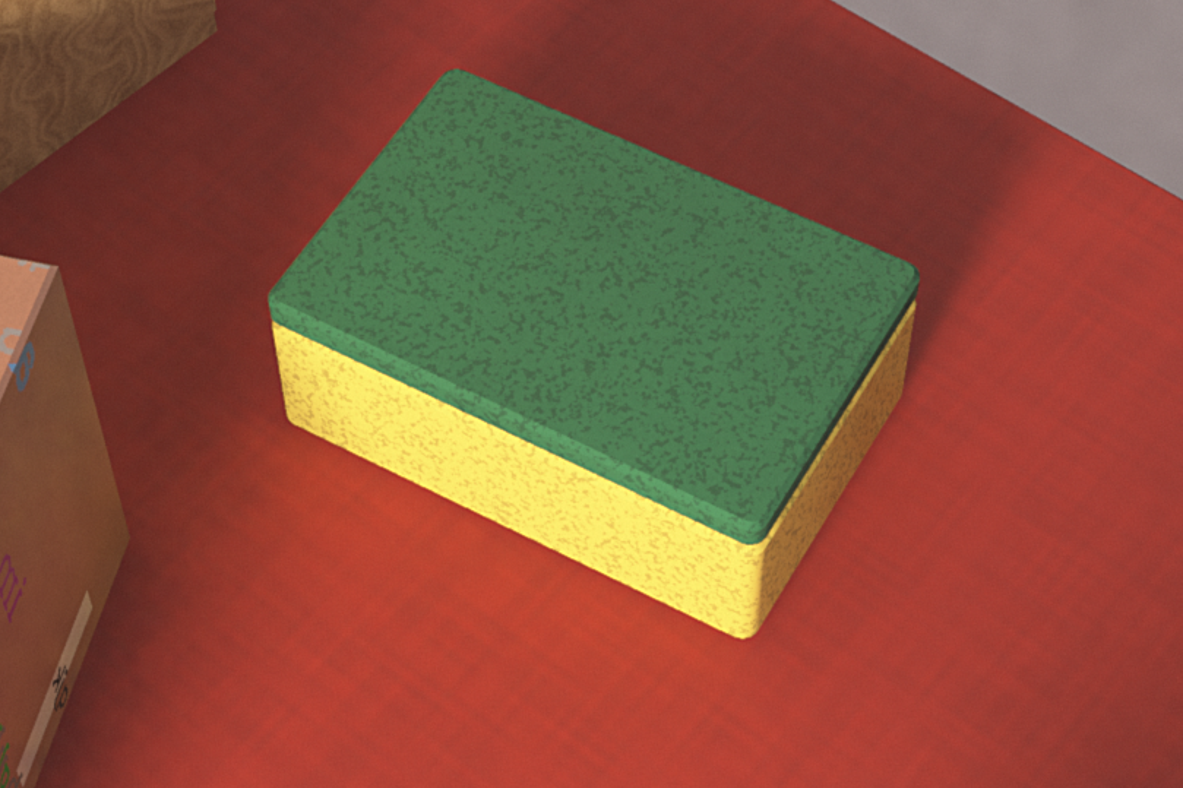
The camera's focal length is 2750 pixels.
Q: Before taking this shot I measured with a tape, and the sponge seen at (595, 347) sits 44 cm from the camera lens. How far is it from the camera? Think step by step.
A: Distance from the camera = 44.0 cm, as given
Answer: 44.0 cm
